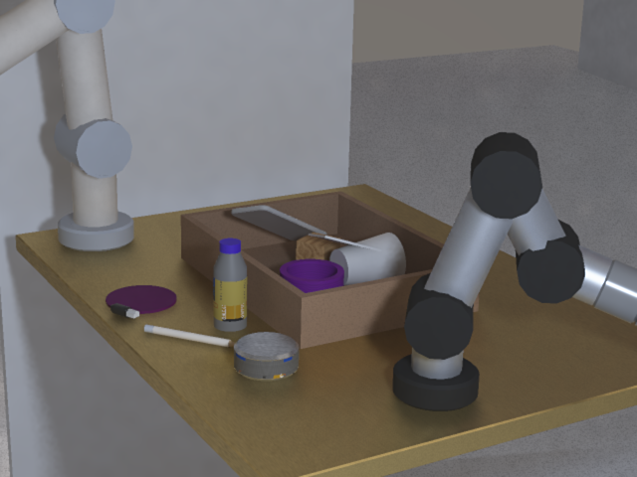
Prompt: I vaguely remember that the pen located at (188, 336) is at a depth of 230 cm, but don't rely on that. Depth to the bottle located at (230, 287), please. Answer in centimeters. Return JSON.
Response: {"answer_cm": 171}

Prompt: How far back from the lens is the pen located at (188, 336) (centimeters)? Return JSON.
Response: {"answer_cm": 169}

